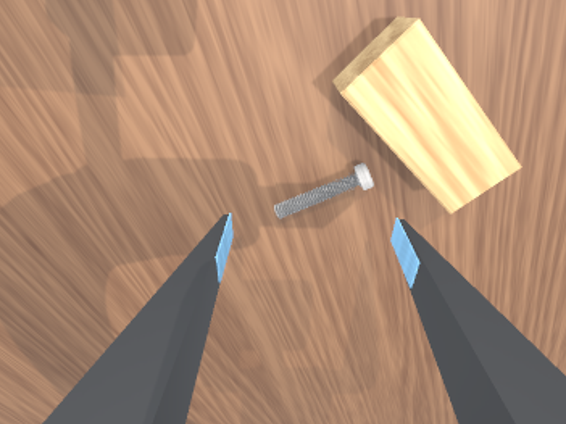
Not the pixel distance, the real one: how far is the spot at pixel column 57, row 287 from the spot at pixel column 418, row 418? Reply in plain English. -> approx 32 cm
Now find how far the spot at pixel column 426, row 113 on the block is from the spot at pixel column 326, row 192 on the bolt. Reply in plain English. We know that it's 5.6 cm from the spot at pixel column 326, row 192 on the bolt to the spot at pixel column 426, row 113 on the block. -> Using the given value, 5.6 cm.
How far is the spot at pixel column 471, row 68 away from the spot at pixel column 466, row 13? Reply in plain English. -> 2.1 cm
